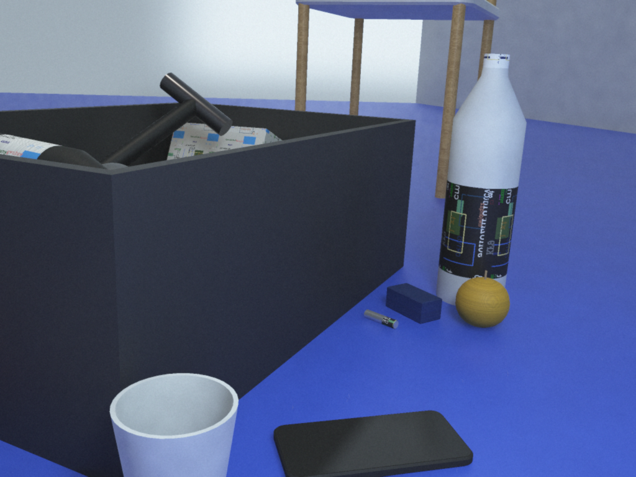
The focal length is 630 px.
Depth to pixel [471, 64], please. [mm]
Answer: Estimated at 4976mm.
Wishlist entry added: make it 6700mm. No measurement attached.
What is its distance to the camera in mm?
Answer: 4976mm, roughly.
